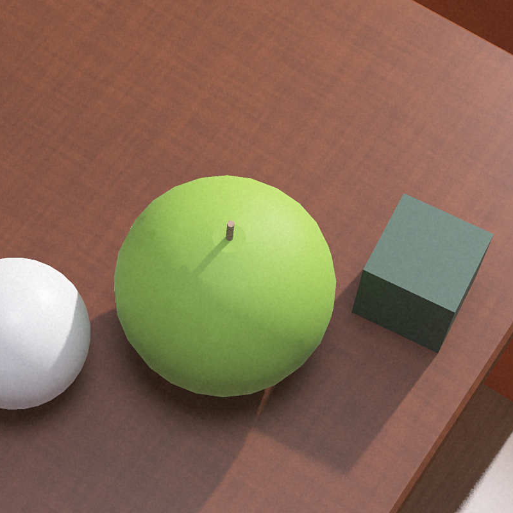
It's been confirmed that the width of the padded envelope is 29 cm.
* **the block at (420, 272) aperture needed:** 4 cm
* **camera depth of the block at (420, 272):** 57 cm
